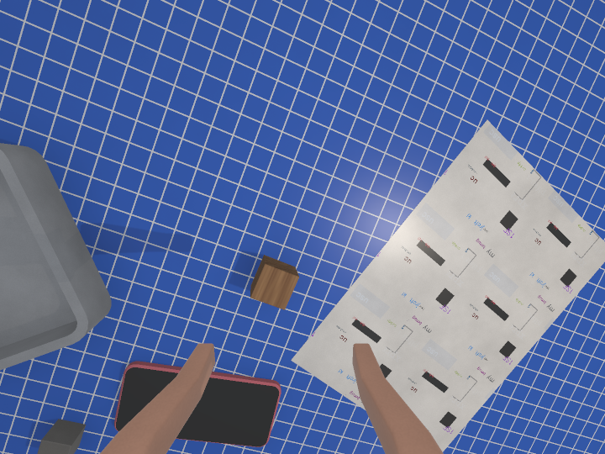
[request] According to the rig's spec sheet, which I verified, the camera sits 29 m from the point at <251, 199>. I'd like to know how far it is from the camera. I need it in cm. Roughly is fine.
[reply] About 29 cm, going by the photo. Is 29 m a typo?
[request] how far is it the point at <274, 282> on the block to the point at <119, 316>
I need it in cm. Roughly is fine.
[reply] 14 cm or so.
